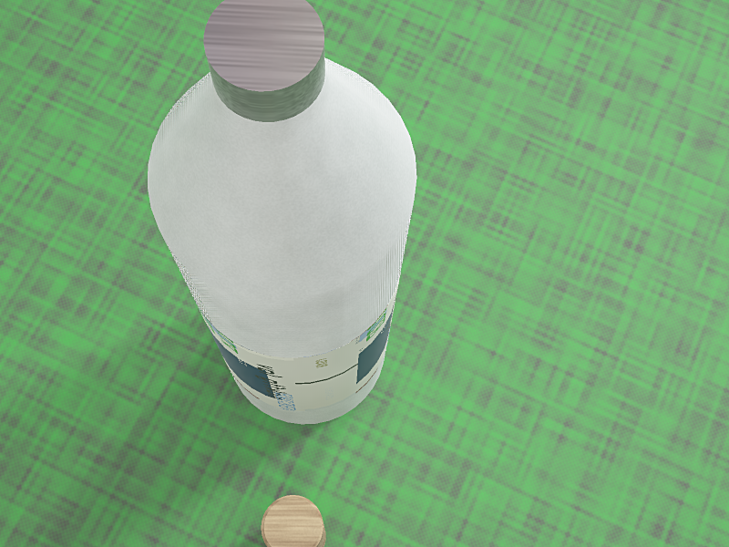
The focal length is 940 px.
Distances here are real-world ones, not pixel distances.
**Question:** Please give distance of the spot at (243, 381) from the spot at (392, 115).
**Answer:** about 7.7 inches

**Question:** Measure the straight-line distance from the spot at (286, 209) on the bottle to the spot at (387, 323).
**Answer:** about 6.1 inches

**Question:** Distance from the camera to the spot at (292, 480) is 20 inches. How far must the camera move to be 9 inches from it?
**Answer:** 11 inches

